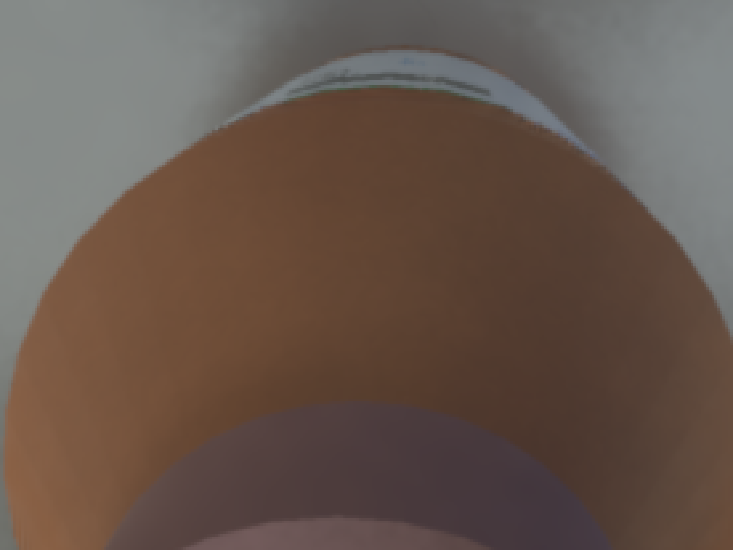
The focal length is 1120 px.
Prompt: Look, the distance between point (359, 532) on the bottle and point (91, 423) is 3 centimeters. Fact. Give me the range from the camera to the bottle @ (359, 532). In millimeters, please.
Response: 46 millimeters.

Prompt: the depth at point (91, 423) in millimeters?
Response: 71 millimeters.

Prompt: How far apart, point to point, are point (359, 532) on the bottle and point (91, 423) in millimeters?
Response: 30 millimeters.

